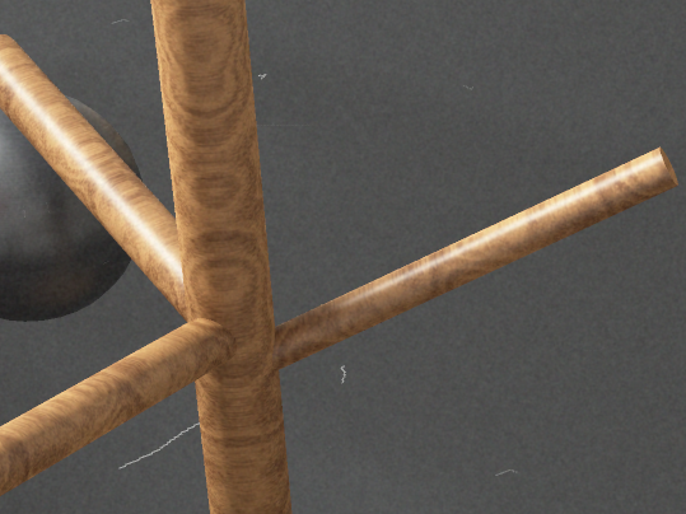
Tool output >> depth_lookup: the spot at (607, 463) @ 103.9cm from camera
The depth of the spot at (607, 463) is 103.9cm.
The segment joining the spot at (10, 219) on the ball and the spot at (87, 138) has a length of 4.2cm.
